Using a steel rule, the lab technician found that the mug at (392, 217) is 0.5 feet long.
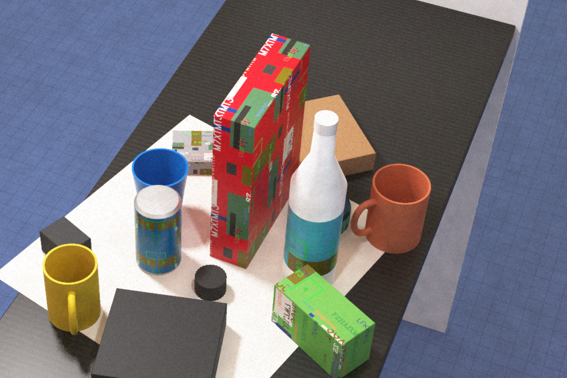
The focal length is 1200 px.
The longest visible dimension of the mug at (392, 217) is 0.5 feet.
